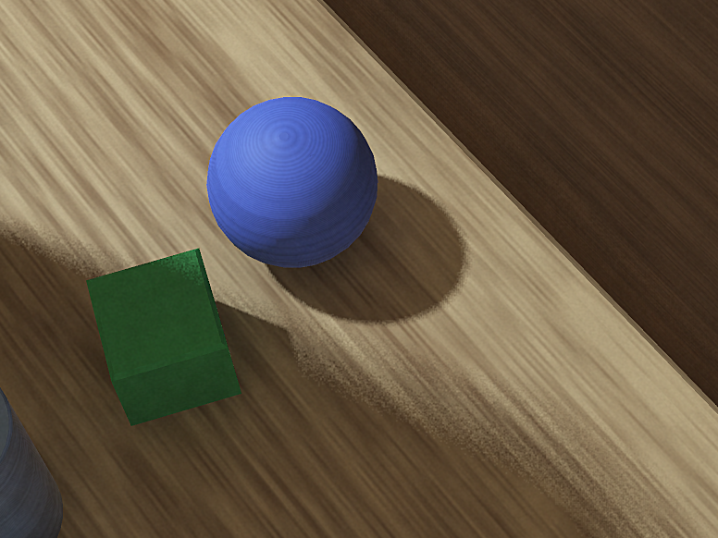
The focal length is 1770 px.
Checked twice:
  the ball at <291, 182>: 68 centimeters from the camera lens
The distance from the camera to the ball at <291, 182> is 68 centimeters.
